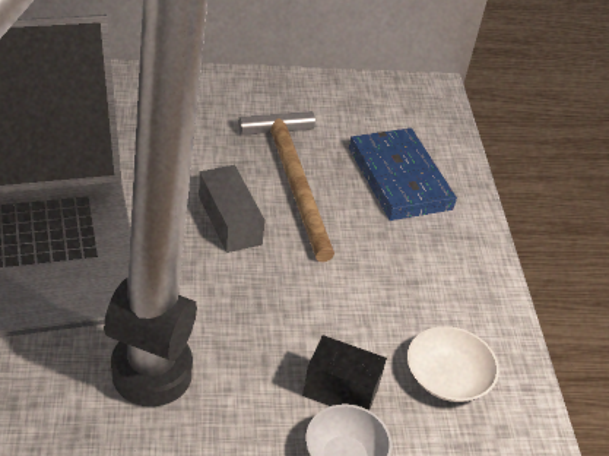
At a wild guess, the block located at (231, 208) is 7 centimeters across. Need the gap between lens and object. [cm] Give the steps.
Actual size ≈ 6.1 cm
Endpoints: (209, 219), (251, 198)
Size in the image = √((251 - 209)² + (219 - 198)²) = 47 px
Focal length ≈ 930 px
Distance = focal length × actual size / size in the image = 930 × 6.1 / 47 = 120.7 cm
